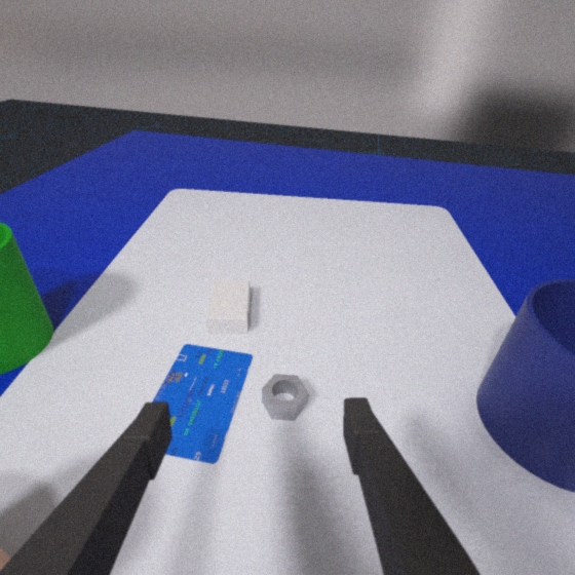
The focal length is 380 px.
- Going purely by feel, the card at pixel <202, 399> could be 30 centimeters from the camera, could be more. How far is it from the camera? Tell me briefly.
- 24.8 centimeters, roughly.
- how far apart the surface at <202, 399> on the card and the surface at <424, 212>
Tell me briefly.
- Looks like 38.8 centimeters.
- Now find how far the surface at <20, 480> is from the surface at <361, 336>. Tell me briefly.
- 23.5 centimeters
